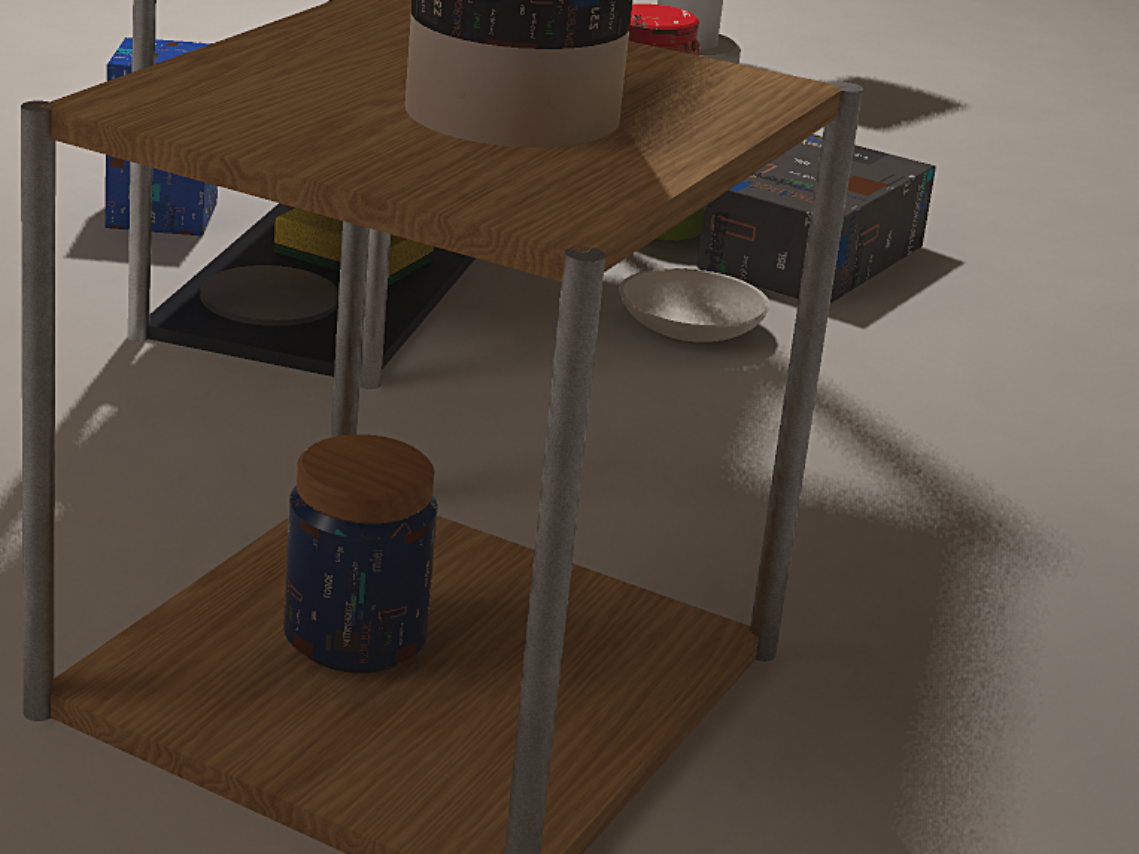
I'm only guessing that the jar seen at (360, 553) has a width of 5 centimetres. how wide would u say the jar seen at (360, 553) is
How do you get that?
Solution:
Distance from the camera ≈ 96.2 cm
Opposite edges: (288, 549), (432, 557)
Span in the image = √((432 − 288)² + (557 − 549)²) = 144 px
Focal length ≈ 2110 px
Real span = distance from the camera × span in the image ÷ focal length = 96.2 × 144 ÷ 2110 = 6.6 cm
